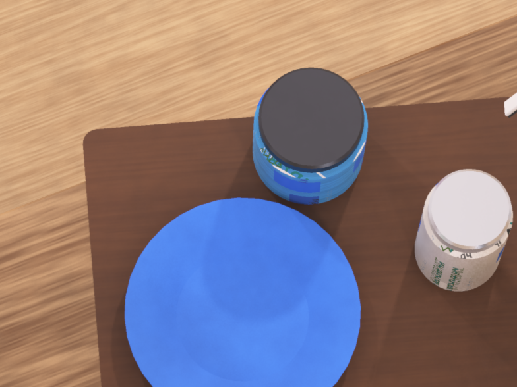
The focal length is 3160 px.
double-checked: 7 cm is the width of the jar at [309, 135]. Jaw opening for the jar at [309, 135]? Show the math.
True size ≈ 7.0 cm (your figure)
Answer: 7.0 cm
